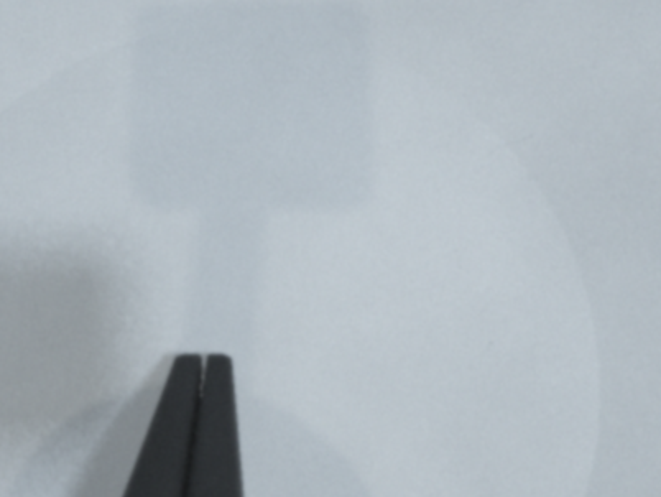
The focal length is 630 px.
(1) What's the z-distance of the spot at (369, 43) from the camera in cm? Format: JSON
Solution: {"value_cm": 14.6}
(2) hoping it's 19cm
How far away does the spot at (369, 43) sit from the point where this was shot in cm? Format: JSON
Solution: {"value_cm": 14.6}
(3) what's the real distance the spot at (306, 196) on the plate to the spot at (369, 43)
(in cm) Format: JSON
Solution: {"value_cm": 3.9}
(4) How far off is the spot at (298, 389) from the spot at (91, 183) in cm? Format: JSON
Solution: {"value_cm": 6.4}
